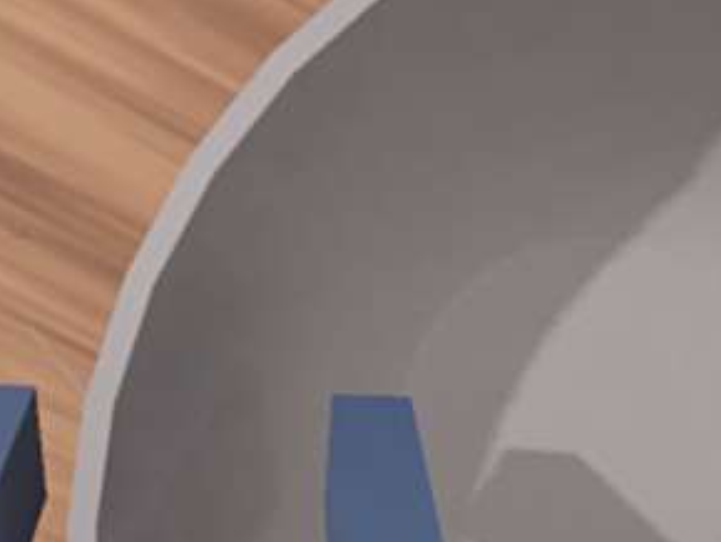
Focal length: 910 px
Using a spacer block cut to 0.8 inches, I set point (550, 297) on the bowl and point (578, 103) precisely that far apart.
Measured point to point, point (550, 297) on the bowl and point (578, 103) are 0.8 inches apart.
